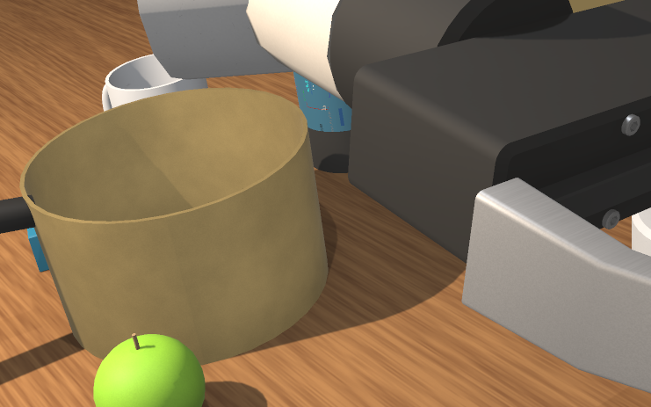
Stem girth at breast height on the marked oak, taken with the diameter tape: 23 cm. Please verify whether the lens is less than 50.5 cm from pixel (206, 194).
no
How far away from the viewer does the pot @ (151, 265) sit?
61.9 cm
